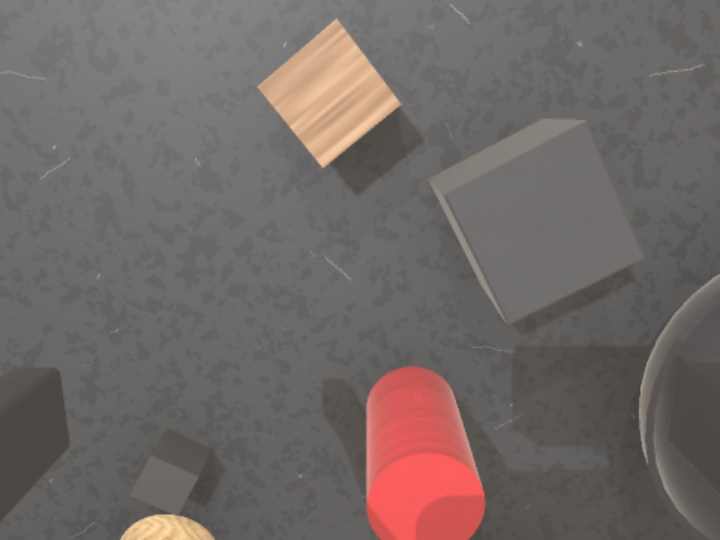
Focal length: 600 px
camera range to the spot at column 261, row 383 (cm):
26
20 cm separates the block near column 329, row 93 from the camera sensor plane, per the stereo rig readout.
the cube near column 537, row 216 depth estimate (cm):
19
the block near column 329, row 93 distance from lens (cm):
20
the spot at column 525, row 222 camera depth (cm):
19
